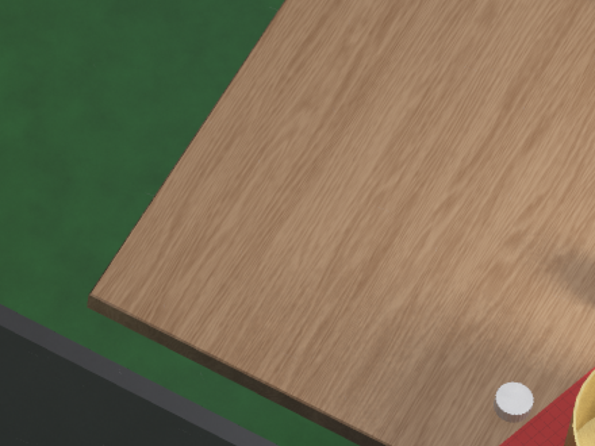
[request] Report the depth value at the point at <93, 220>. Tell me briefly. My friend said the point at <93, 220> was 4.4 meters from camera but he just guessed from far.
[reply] The point at <93, 220> sits 5.59 meters from the camera.
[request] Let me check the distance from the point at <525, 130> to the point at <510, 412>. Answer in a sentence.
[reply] A straight line from the point at <525, 130> to the point at <510, 412> would be 0.37 meters long.
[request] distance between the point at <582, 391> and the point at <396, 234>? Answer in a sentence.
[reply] Taking depth into account, the point at <582, 391> and the point at <396, 234> are 0.33 meters apart.
